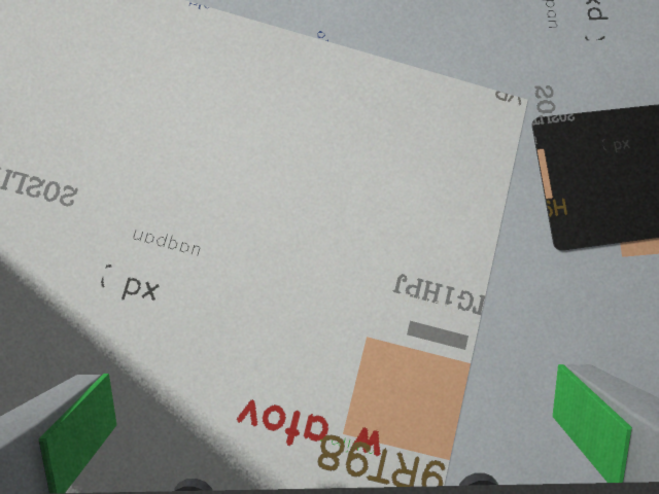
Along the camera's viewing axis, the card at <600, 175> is 0.169m out.
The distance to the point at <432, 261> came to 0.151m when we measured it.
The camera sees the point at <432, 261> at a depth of 0.151m.
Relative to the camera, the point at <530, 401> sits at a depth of 0.149m.
